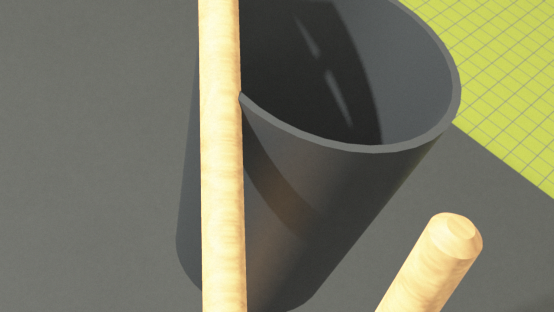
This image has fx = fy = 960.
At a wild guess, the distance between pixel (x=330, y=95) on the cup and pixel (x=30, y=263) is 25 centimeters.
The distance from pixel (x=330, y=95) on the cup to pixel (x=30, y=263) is 29 centimeters.
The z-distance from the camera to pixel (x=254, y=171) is 29 centimeters.
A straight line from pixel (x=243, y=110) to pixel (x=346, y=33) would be 8 centimeters long.
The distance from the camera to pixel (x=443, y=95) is 31 centimeters.
